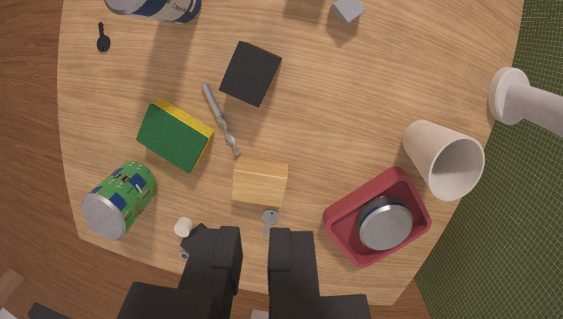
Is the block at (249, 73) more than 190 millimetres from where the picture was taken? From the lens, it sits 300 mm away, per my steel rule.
Yep.

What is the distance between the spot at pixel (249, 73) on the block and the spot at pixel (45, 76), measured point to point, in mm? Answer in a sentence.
Going straight from the spot at pixel (249, 73) on the block to the spot at pixel (45, 76) covers 1521 millimetres.

